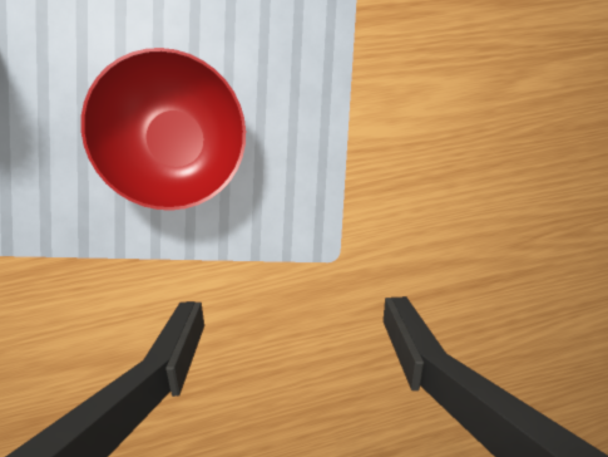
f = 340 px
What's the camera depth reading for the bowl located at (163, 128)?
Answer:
35.4 cm
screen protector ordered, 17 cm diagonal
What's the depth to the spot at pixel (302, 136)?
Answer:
38.7 cm
